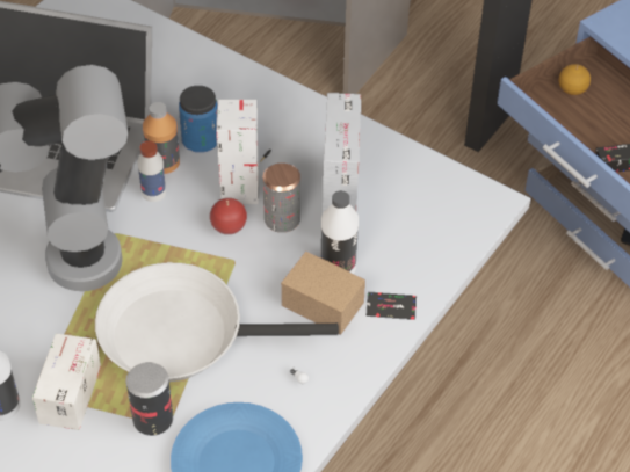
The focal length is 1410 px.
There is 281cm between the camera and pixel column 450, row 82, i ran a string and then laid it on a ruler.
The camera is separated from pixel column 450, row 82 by 281cm.
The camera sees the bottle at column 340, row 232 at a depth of 179cm.
